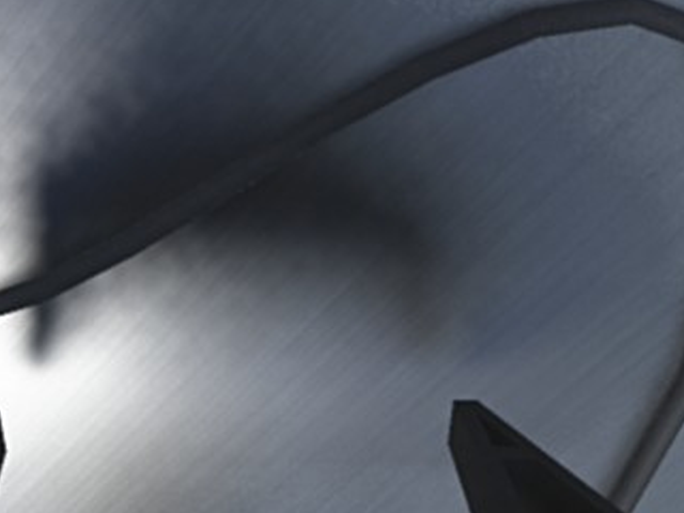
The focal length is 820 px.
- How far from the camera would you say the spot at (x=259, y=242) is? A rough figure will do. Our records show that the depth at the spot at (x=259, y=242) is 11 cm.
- 11 cm
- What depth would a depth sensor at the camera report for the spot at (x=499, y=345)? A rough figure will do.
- 12 cm
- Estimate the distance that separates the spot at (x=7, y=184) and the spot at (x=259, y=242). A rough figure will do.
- 3 cm
